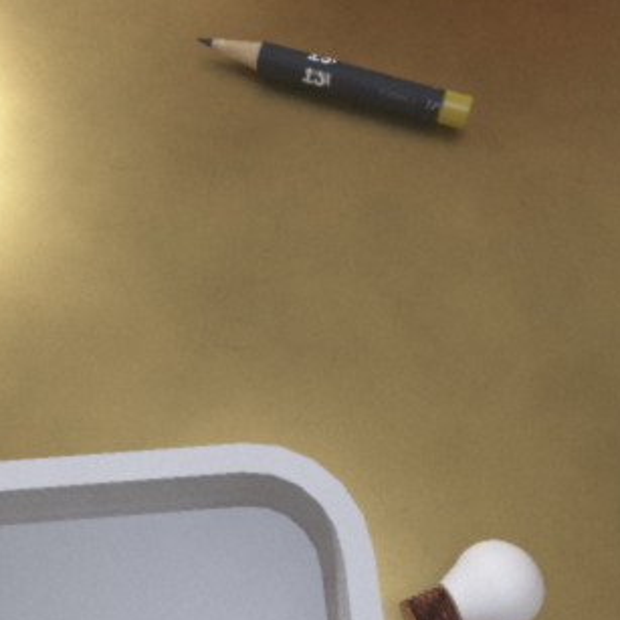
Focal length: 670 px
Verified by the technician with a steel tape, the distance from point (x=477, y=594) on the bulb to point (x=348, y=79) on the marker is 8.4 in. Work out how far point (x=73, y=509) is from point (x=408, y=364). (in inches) It comes to 5.2 in.
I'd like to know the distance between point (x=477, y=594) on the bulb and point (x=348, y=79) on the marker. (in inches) 8.4 in, going by the figure you gave.
